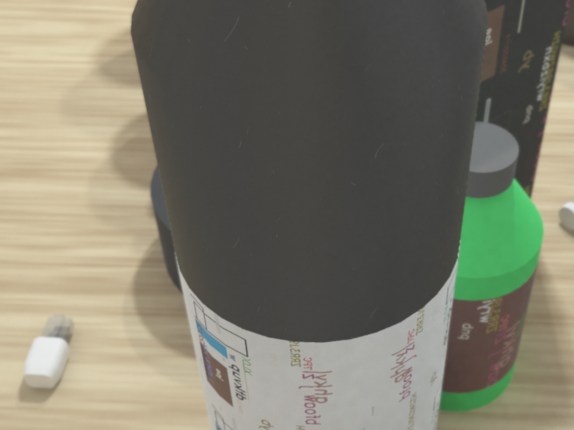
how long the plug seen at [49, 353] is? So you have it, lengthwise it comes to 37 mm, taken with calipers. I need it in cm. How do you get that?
Real size ≈ 3.7 cm (as stated)
So the length is 3.7 cm.
